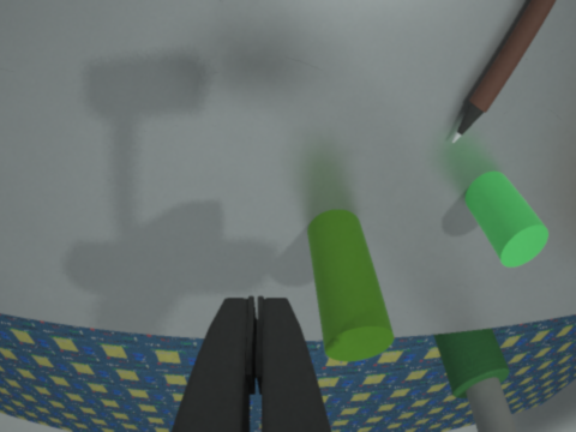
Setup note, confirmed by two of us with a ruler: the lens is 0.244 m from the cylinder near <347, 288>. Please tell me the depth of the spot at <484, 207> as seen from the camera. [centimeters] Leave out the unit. 27.8
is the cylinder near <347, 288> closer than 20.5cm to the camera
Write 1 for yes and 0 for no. 0
